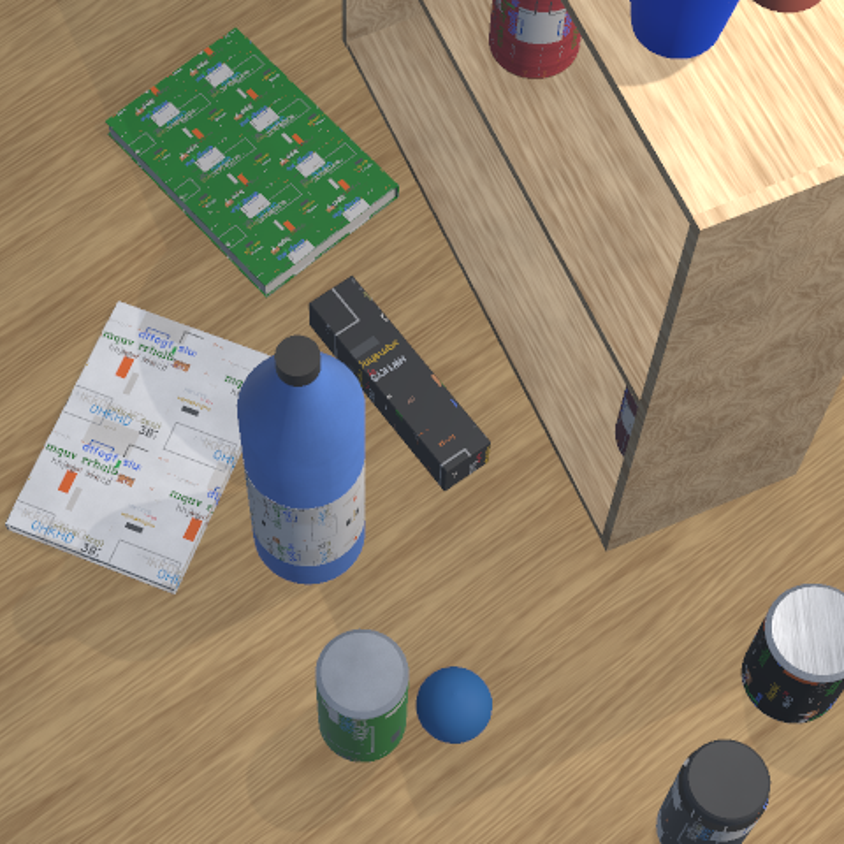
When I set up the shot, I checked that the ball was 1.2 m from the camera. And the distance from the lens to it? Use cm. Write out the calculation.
Depth ≈ 120.0 cm (as stated)
There's nothing to calculate: the depth is 120.0 cm.
